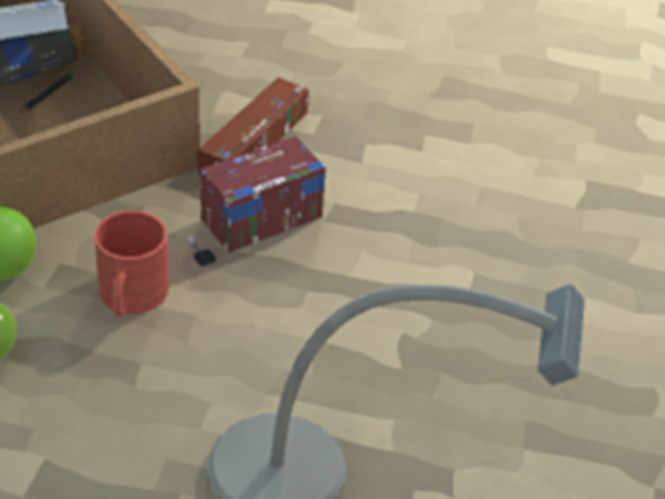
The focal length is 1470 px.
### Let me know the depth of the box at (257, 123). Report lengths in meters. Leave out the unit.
1.76

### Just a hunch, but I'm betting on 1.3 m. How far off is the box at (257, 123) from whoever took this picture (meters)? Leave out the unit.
1.76

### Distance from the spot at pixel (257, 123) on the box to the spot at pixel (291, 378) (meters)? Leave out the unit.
0.52

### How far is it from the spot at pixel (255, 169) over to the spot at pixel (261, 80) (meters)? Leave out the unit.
0.28

